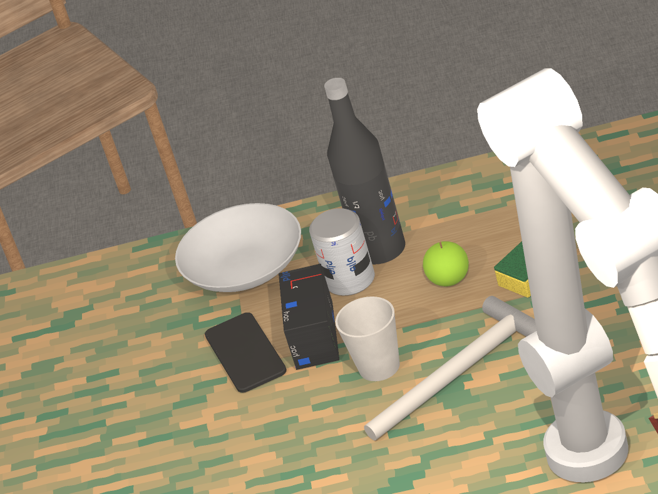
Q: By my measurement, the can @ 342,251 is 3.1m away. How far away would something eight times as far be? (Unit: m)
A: 24.8
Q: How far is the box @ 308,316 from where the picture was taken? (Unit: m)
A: 3.02
